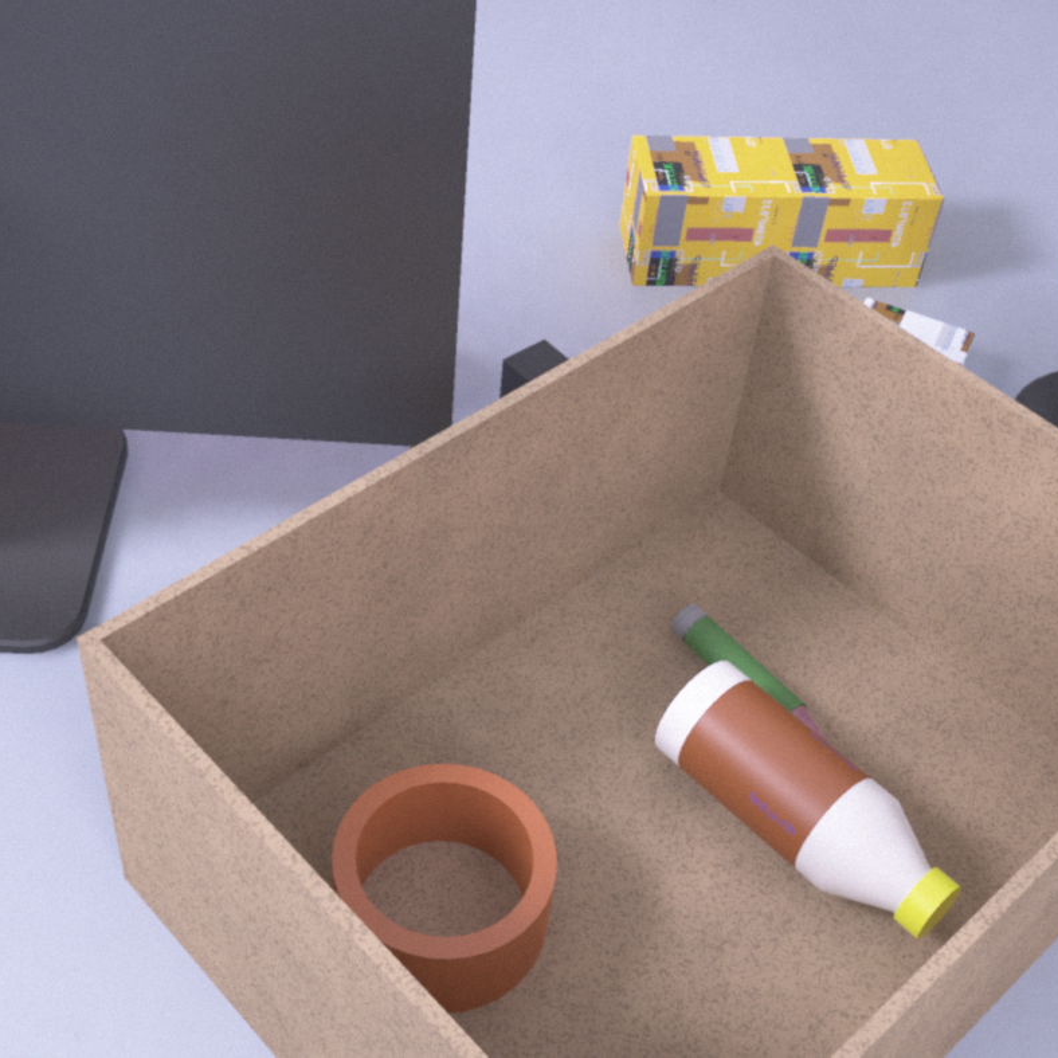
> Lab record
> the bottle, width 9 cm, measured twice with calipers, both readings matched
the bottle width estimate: 9 cm
